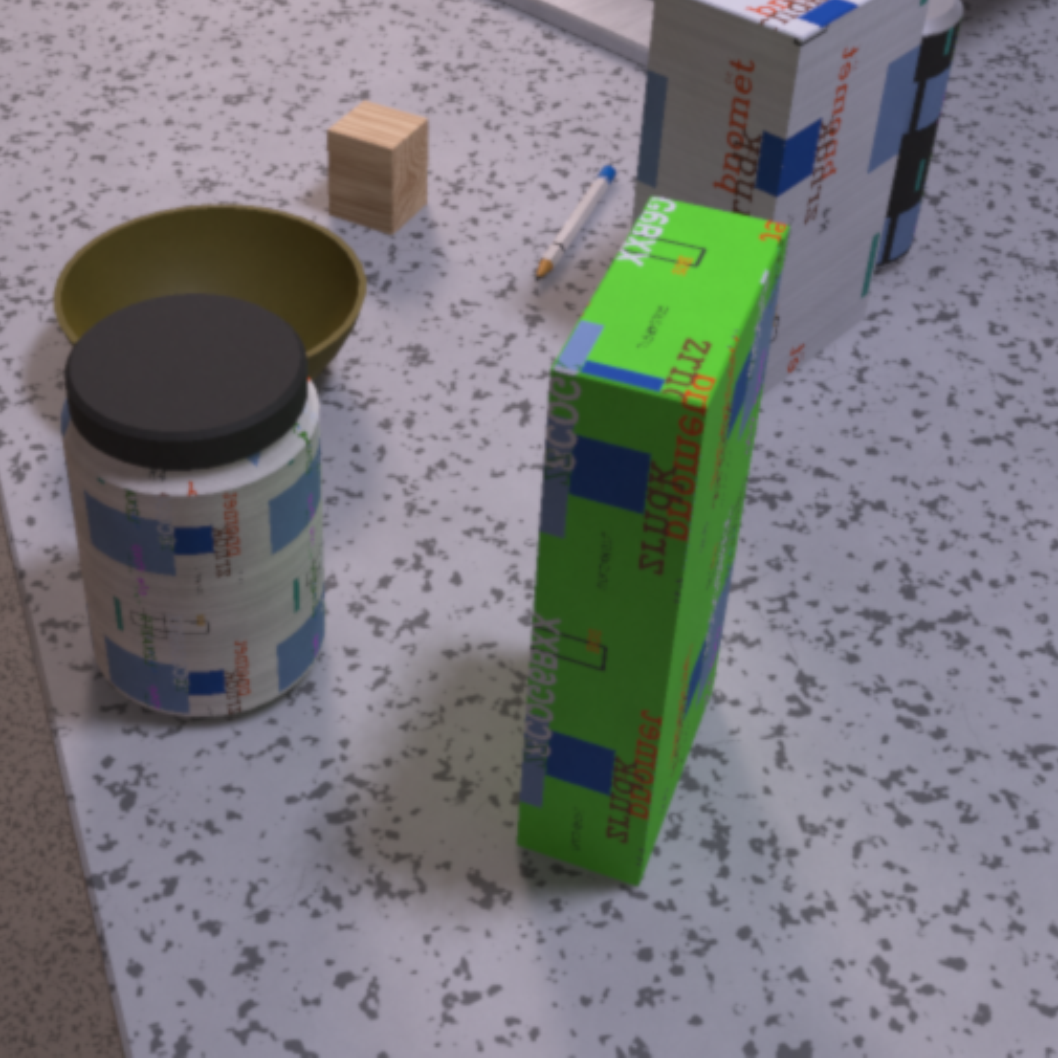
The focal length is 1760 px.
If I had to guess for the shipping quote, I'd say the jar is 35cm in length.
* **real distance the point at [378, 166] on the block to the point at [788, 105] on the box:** 22cm
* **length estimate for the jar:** 14cm
